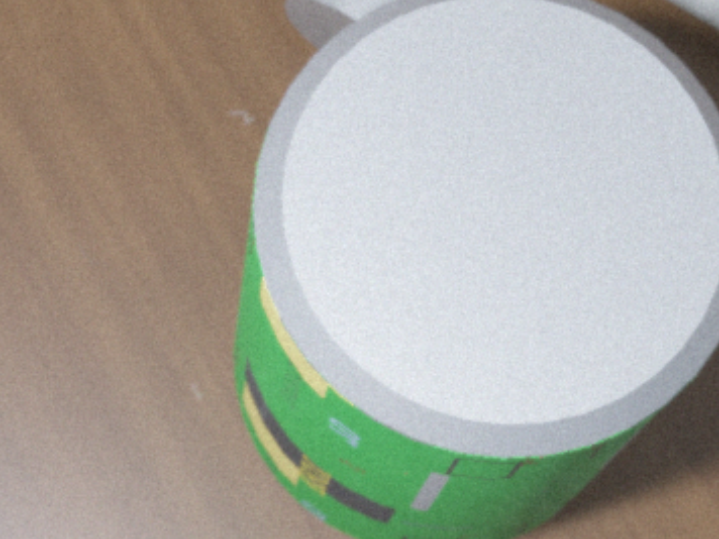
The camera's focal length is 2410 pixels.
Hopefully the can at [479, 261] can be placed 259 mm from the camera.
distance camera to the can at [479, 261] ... 354 mm.
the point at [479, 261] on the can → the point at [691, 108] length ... 40 mm.
